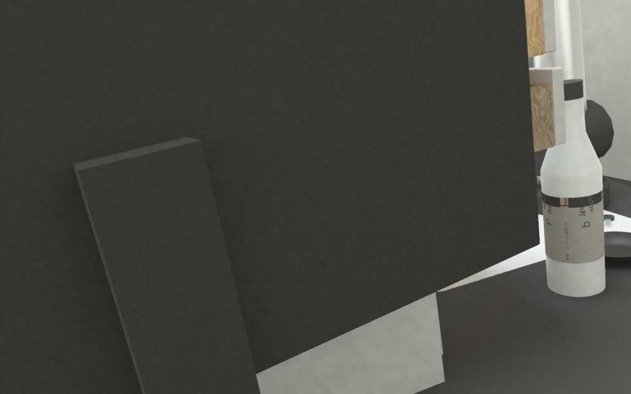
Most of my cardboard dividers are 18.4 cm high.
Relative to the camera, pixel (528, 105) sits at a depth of 39.1 cm.
